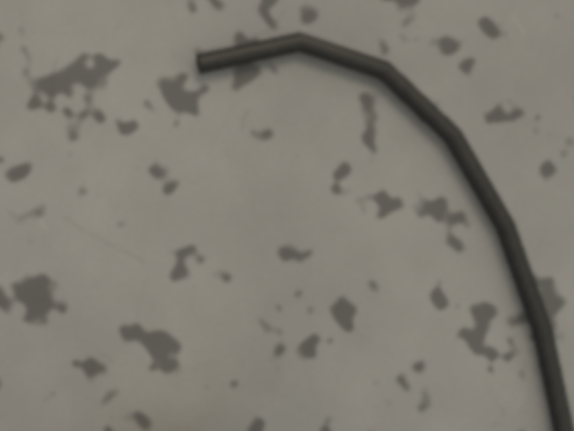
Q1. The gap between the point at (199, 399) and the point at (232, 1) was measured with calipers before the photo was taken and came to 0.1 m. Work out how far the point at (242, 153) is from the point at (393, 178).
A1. about 0.04 m

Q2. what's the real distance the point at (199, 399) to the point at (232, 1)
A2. 0.1 m

